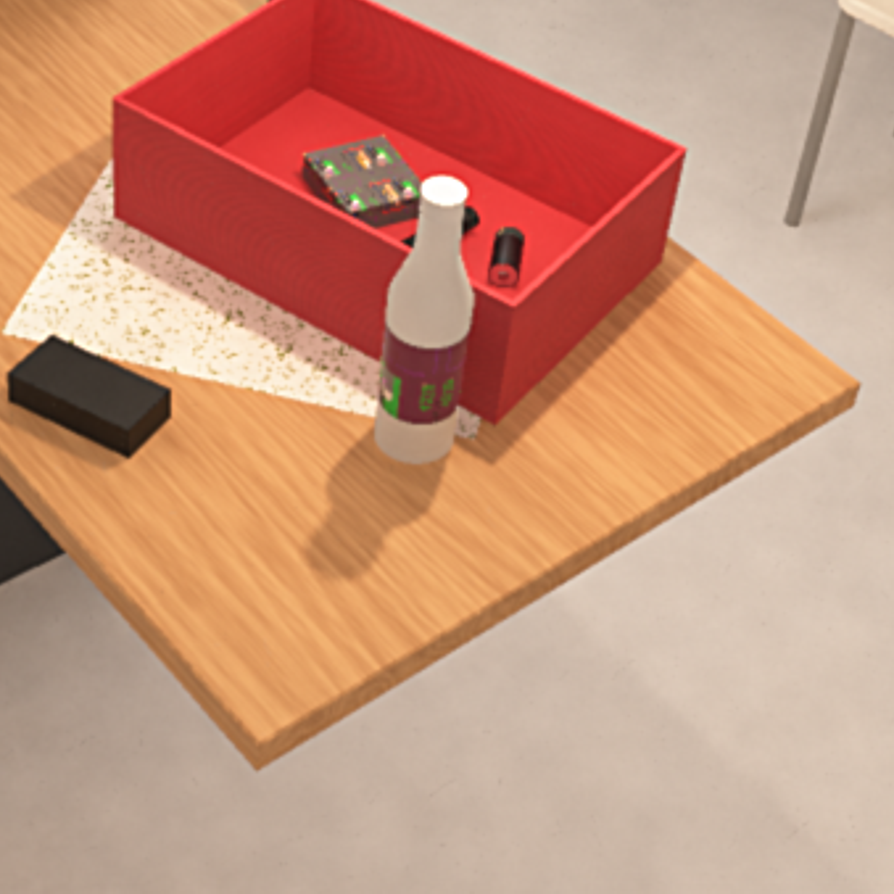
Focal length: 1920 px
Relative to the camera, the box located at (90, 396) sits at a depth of 4.5 ft.
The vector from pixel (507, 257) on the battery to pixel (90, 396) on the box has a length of 1.2 ft.
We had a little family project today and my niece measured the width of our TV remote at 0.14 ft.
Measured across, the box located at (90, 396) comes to 0.2 ft.
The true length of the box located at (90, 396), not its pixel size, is 0.4 ft.
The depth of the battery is 5.1 ft.
